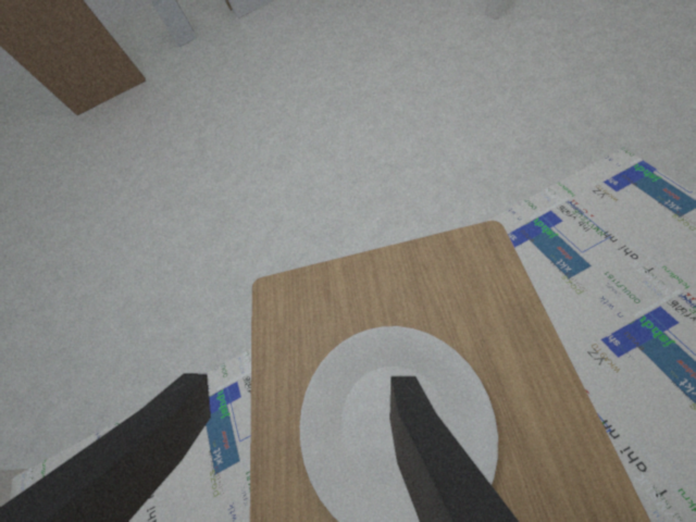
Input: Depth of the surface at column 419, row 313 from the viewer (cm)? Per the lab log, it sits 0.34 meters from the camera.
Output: 34
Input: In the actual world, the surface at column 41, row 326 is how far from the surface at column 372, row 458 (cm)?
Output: 141.5
